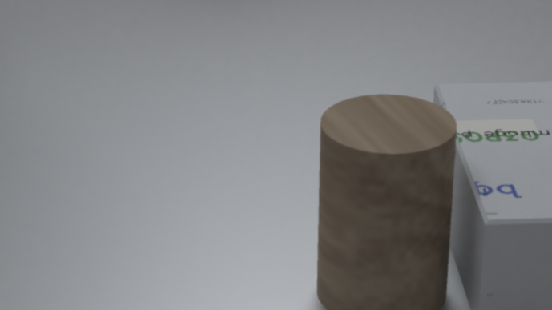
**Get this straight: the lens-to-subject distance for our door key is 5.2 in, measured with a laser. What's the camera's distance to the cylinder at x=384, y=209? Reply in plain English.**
15.5 in.

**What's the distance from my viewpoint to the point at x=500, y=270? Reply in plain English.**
It's roughly 15.7 in from the lens.

